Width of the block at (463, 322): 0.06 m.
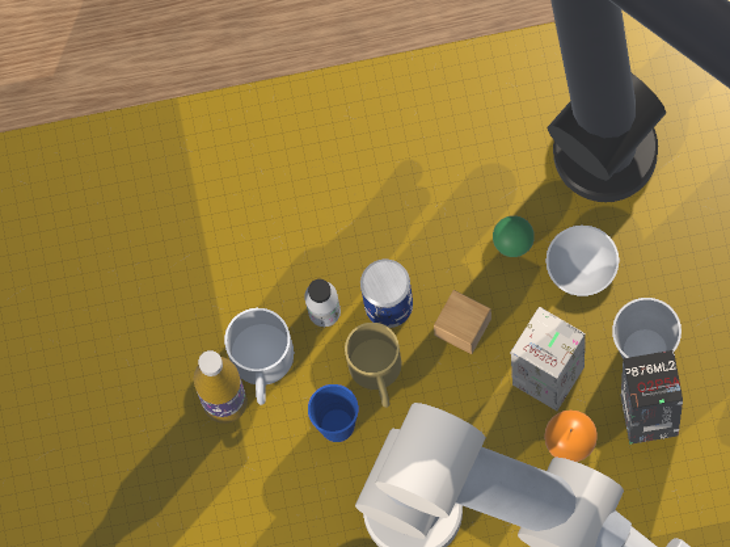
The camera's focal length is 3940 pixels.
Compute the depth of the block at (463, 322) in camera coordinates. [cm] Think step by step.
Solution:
Actual size = 6.0 cm, as given
Edge pixels: (442, 311), (483, 332)
Size in the image = √((483 - 442)² + (332 - 311)²) = 46 px
Distance from the camera = focal length · actual size / size in the image = 3940 · 6.0 / 46 = 513.9 cm
